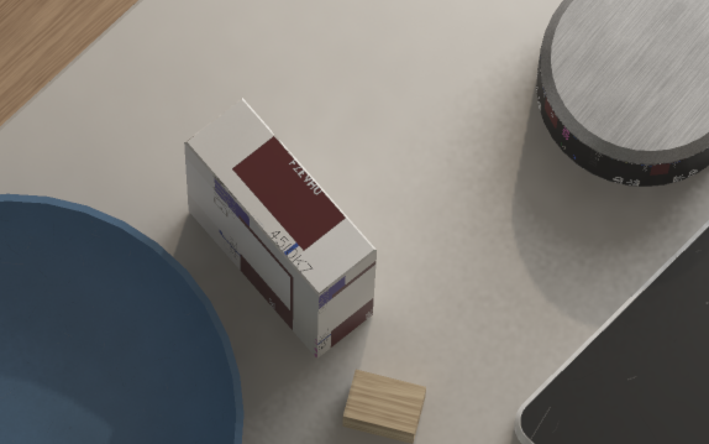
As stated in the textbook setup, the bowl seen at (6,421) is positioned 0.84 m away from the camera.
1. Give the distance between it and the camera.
0.84 m.
